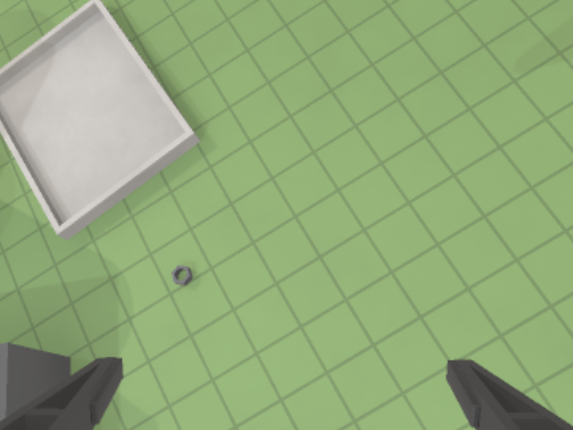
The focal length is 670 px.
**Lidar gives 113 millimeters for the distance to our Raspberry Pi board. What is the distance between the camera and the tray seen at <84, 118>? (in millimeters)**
409

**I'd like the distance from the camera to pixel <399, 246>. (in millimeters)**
340

